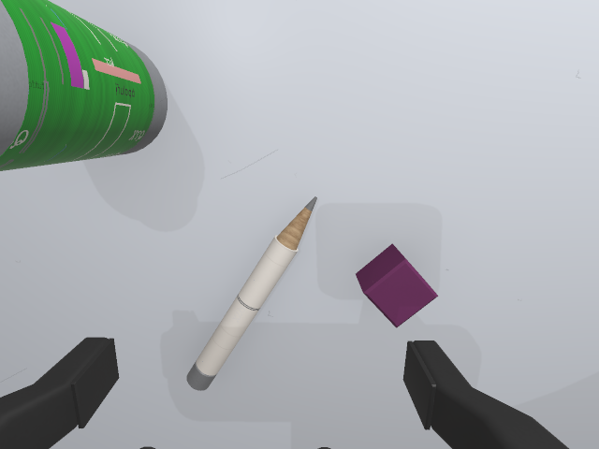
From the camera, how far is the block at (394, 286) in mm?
160
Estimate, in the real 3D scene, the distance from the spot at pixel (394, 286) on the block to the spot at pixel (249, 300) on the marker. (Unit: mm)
70
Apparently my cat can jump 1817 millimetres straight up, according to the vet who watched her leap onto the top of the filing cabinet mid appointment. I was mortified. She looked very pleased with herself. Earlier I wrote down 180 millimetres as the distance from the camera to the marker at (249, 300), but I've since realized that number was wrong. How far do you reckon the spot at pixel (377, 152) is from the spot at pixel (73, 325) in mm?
186
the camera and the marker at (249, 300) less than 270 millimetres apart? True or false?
true
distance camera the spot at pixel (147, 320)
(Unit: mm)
192
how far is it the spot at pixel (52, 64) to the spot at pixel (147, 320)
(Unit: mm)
141
